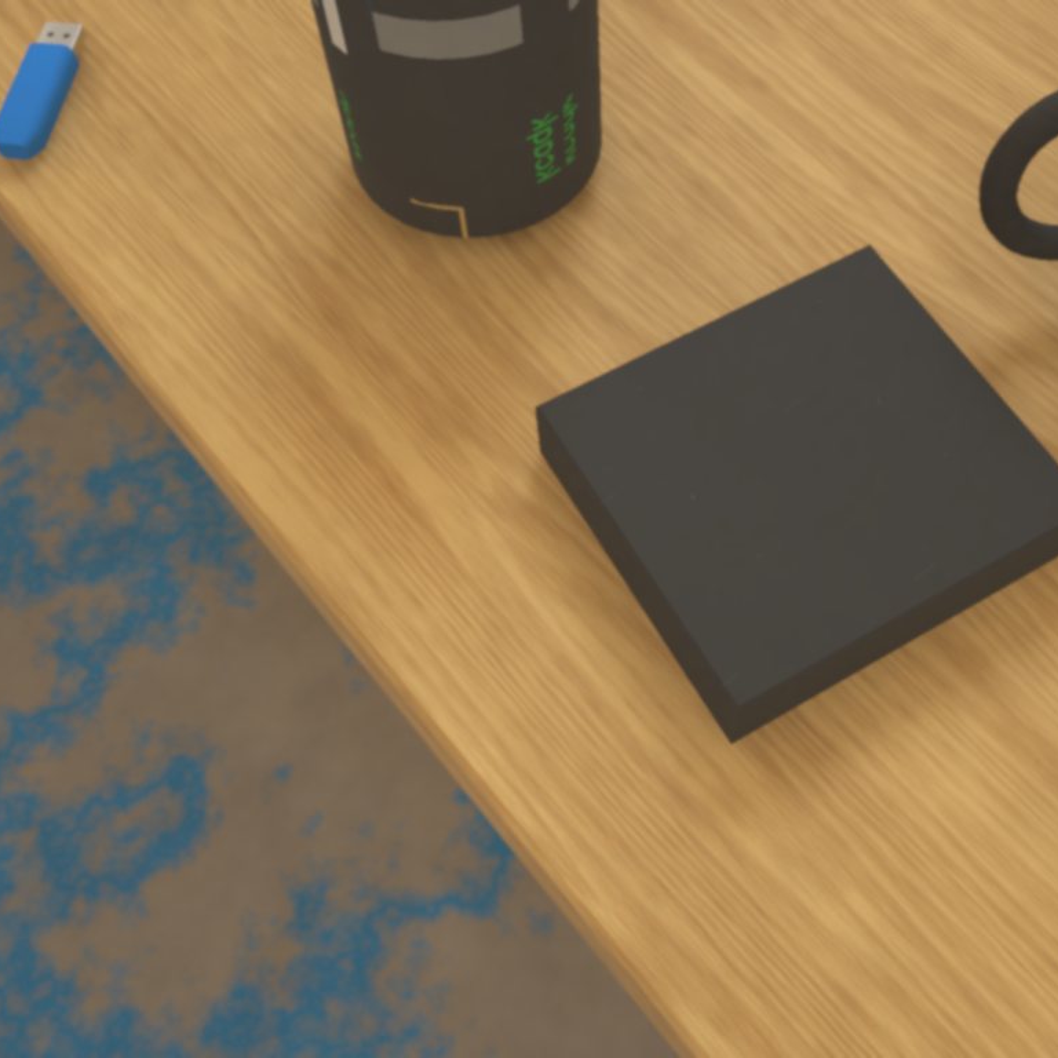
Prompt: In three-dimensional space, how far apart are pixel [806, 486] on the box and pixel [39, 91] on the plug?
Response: 0.269 meters

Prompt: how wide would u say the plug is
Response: 0.016 meters

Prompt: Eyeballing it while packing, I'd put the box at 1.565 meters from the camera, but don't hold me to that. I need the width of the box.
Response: 0.106 meters

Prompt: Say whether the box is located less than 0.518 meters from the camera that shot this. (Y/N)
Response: Y

